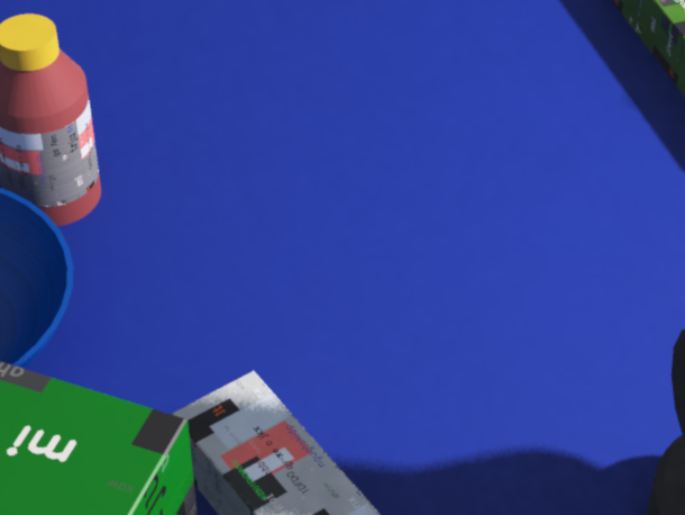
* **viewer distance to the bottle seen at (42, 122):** 0.835 meters.
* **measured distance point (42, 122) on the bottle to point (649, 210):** 0.332 meters.
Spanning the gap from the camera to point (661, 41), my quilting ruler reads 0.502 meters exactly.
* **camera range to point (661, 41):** 0.502 meters.
